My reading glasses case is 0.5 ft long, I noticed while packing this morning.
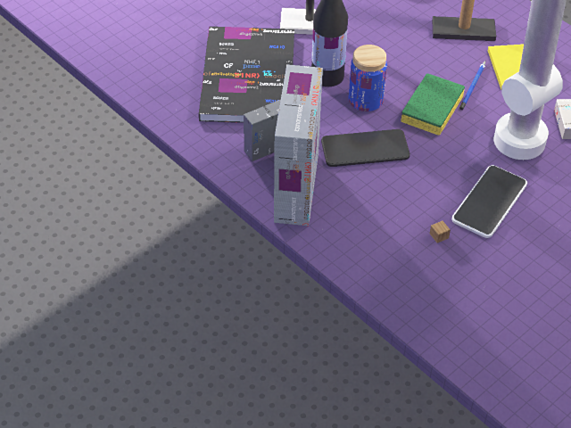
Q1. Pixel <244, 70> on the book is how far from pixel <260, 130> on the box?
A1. 0.7 ft

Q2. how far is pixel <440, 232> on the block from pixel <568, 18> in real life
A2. 5.6 ft

